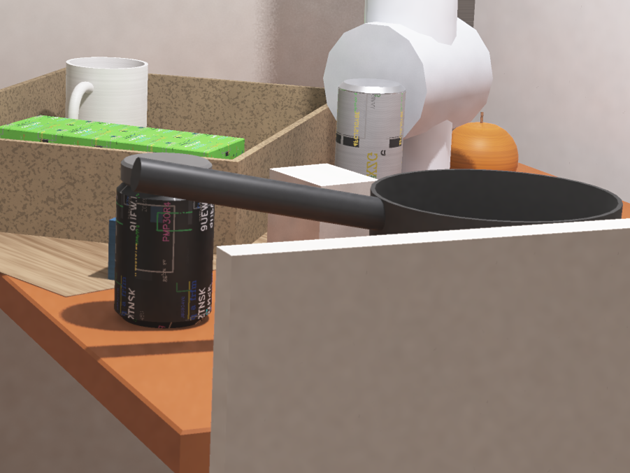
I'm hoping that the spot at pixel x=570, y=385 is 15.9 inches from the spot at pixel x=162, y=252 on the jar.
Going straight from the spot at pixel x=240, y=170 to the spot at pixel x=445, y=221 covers 11.5 inches.
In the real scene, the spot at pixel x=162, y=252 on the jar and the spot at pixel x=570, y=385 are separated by 12.3 inches, point to point.
